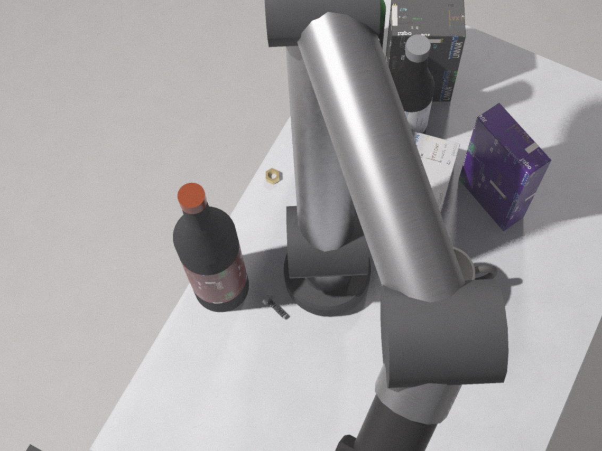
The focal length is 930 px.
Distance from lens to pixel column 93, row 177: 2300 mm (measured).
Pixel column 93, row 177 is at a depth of 2300 mm.
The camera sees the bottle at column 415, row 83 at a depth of 1210 mm.
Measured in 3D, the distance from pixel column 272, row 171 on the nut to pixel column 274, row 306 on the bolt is 206 mm.
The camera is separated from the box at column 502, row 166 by 1191 mm.
